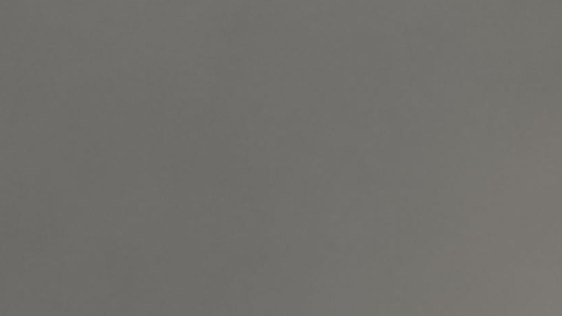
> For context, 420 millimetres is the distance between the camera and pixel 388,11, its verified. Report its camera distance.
420 millimetres.
